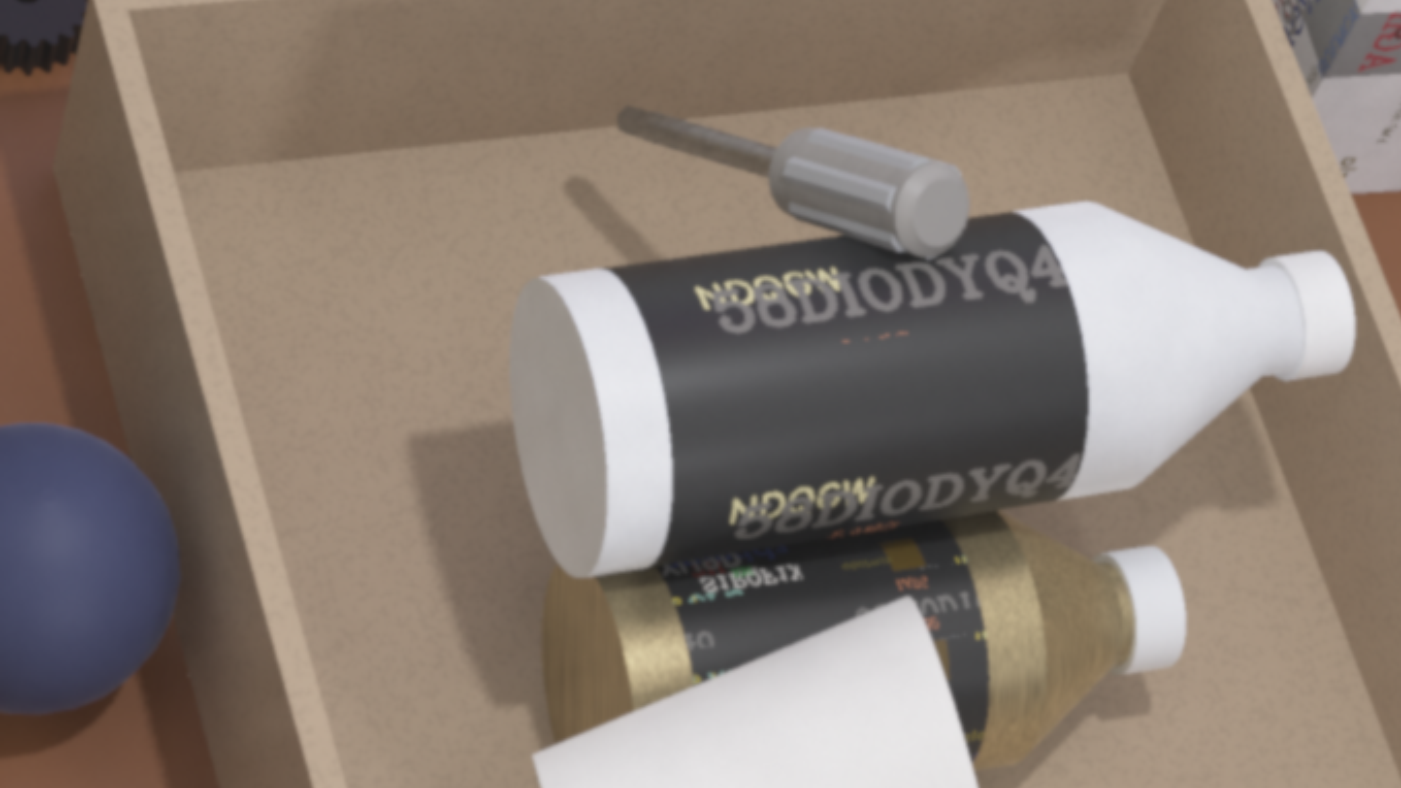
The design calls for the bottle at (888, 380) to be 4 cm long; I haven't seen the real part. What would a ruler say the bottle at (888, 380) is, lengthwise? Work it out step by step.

Depth ≈ 114.9 cm
Edges: (517, 433), (1352, 311)
Size in pixels = √((1352 − 517)² + (433 − 311)²) = 844 px
Focal length ≈ 4870 px
Physical size = depth × size in pixels ÷ focal length = 114.9 × 844 ÷ 4870 = 19.9 cm
